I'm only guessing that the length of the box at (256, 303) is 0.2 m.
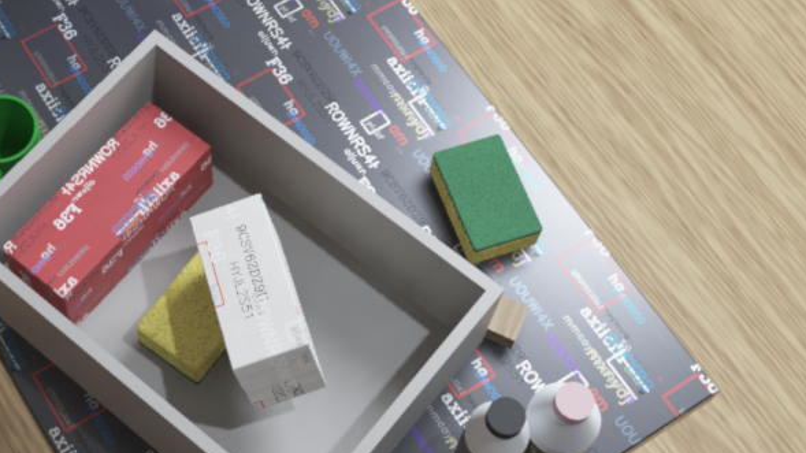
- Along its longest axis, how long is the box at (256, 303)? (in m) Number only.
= 0.16
